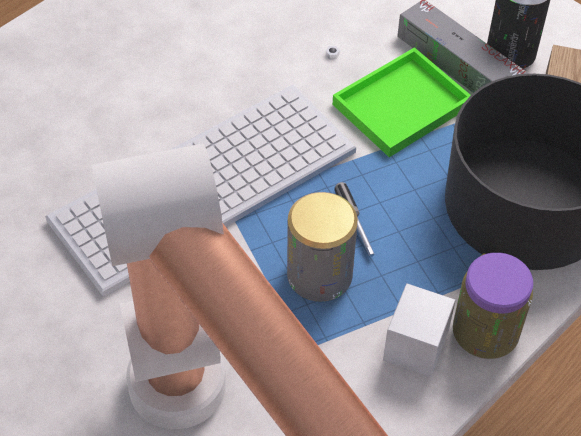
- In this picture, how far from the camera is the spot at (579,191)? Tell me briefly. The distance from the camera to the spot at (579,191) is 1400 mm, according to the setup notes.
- 1400 mm from the camera.
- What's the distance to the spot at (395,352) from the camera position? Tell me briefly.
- The depth is 1237 mm.
